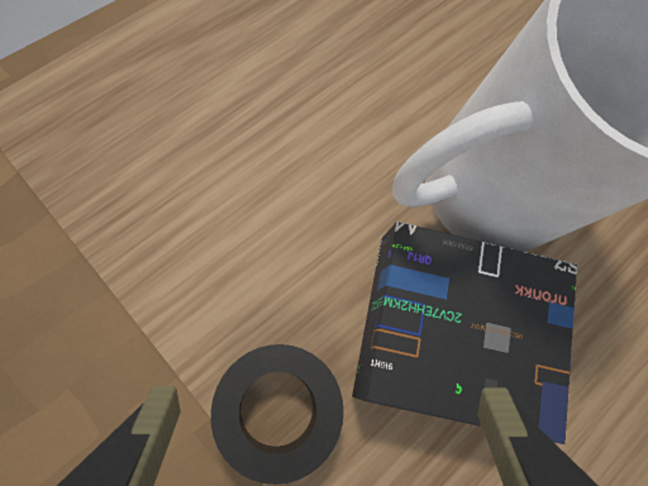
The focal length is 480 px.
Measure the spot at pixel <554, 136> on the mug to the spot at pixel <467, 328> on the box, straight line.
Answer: 0.087 m
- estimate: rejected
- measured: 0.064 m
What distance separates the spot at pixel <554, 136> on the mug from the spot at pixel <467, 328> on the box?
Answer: 0.064 m
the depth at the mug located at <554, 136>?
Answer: 0.111 m
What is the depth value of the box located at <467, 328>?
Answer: 0.148 m
